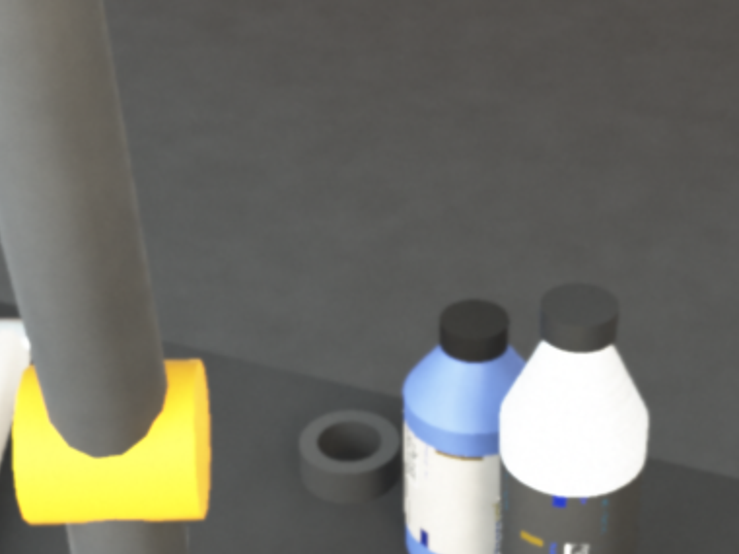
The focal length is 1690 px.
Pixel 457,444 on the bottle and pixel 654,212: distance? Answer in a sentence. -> As the crow flies, pixel 457,444 on the bottle to pixel 654,212 is 65.4 inches.
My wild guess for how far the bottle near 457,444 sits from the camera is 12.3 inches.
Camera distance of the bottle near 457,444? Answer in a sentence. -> The camera is separated from the bottle near 457,444 by 28.8 inches.
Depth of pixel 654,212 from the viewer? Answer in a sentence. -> The distance from the camera to pixel 654,212 is 92.3 inches.
